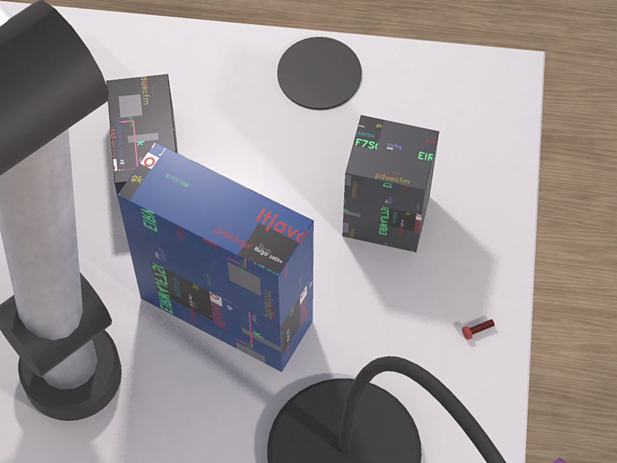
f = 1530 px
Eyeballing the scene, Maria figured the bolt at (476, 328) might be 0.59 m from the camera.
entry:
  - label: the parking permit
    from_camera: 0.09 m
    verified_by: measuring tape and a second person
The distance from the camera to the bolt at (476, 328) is 1.5 m.
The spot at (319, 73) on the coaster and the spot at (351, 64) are 0.04 m apart.
